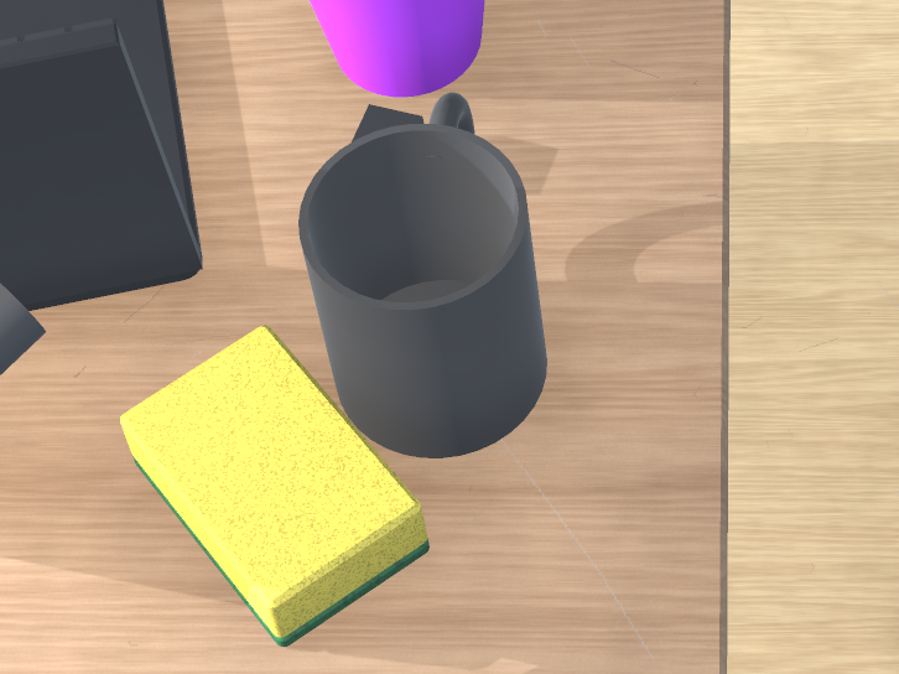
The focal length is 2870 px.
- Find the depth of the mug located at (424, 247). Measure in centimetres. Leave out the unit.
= 102.8
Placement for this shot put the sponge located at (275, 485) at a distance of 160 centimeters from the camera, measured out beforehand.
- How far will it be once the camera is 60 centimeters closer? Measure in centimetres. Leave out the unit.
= 100
